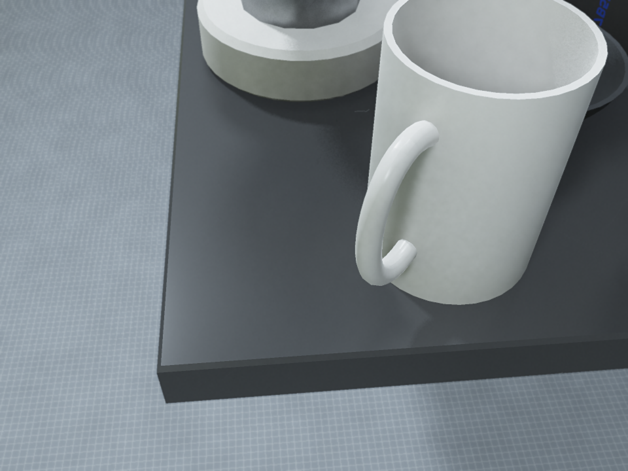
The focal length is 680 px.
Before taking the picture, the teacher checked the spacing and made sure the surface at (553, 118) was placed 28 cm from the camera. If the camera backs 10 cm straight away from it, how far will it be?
38 cm
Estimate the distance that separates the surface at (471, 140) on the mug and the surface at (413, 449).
102 cm
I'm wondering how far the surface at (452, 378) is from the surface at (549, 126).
15 cm
